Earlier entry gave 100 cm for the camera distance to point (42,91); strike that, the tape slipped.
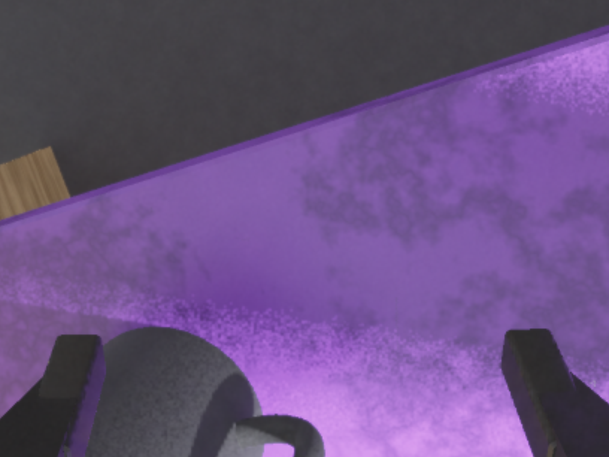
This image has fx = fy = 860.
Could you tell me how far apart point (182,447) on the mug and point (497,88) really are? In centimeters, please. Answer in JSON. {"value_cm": 15.1}
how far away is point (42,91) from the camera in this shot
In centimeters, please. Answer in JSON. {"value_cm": 111.5}
